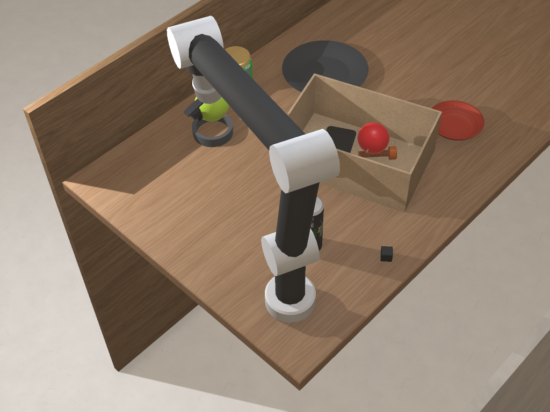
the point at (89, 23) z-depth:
358 centimetres
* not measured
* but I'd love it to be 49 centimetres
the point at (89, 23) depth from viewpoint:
358 centimetres
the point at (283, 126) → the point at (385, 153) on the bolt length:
63 centimetres
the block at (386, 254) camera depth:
161 centimetres
